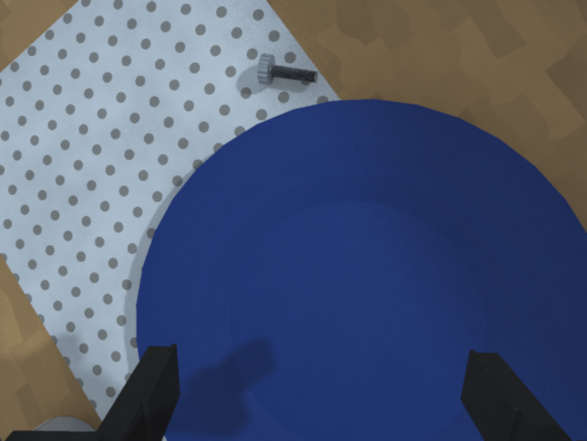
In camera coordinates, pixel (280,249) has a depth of 184 millimeters.
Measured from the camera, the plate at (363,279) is 177 millimeters away.
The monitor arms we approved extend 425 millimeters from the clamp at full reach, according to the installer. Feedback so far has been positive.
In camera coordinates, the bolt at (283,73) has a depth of 178 millimeters.
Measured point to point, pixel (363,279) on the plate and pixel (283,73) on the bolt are 108 millimeters apart.
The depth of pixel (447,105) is 175 millimeters.
